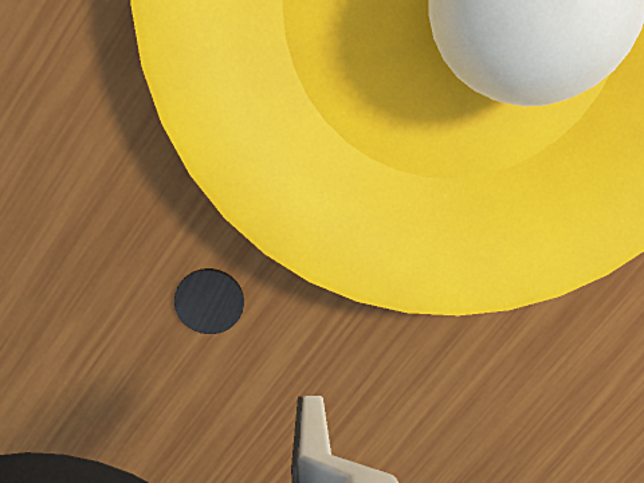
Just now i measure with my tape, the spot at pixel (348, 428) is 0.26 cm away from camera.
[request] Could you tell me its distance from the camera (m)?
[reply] It looks closer to 0.257 meters, so I'd double-check that 0.26 cm.
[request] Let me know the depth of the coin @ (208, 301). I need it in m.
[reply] about 0.238 meters
